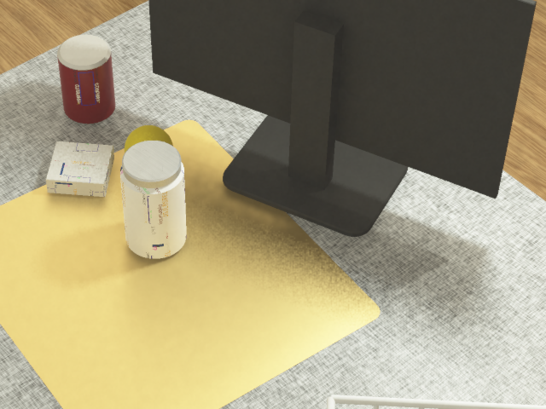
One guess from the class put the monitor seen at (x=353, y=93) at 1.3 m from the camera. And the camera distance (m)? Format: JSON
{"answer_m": 1.77}
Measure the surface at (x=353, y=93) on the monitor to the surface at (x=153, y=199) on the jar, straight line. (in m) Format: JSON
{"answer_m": 0.29}
